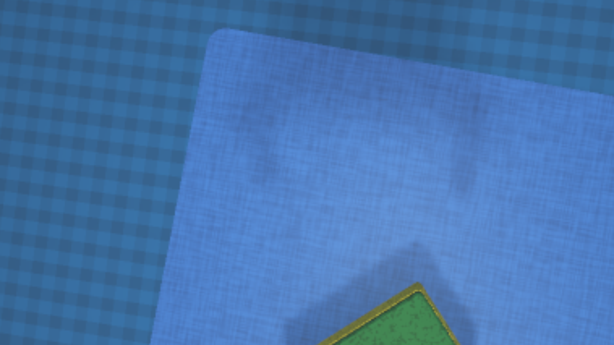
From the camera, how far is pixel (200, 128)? about 24.6 centimetres
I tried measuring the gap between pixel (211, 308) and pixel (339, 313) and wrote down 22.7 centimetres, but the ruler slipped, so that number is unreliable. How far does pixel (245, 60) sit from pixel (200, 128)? about 4.9 centimetres
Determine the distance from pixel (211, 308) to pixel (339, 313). about 7.7 centimetres
